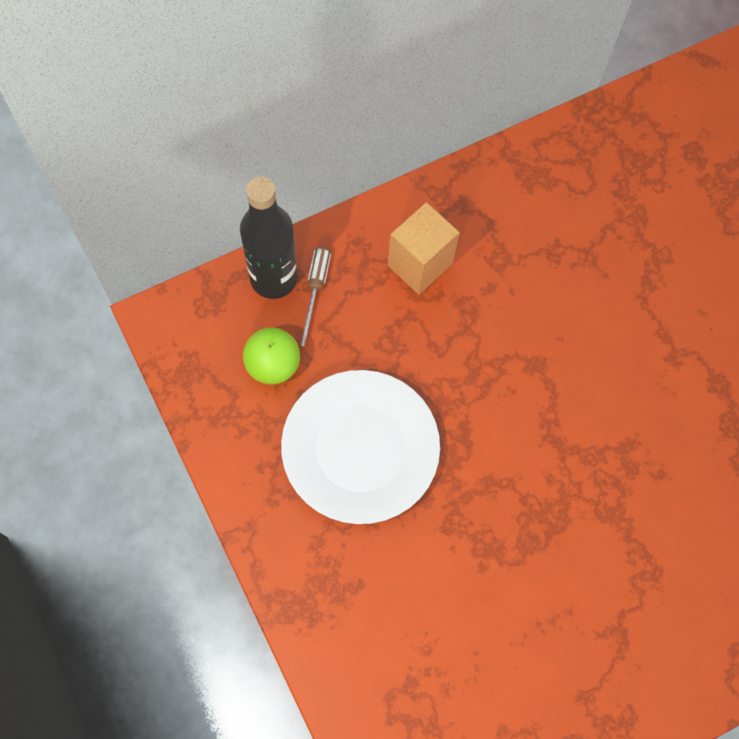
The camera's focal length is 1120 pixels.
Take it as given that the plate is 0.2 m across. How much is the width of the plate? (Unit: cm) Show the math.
Actual size ~ 20.0 cm (your figure)
So the width is 20.0 cm.
